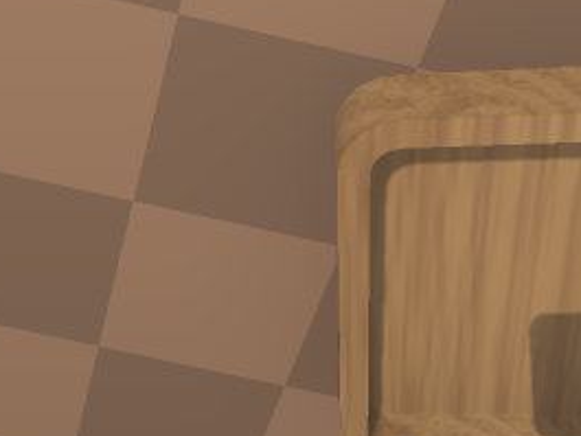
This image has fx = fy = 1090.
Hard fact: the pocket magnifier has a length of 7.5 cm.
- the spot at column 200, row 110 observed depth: 25.8 cm.
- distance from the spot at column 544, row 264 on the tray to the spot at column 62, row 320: 13 cm.
